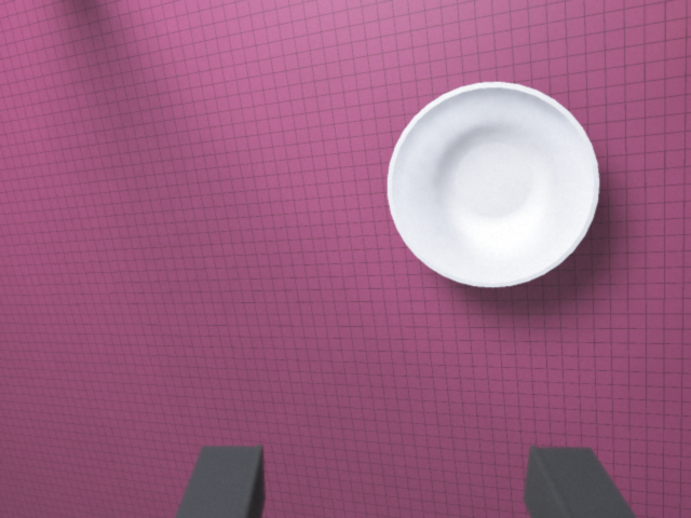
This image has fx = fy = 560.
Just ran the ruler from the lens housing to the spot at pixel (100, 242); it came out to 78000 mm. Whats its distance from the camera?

It looks closer to 552 mm, so I'd double-check that 78000 mm.

